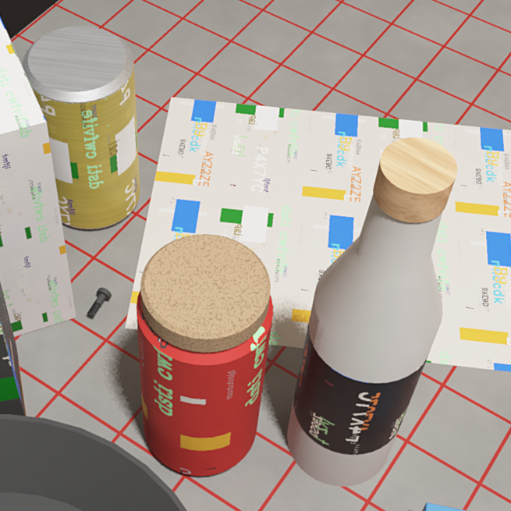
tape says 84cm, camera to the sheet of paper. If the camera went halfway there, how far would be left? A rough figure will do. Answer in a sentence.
Going by the figure you gave, it's 42cm.
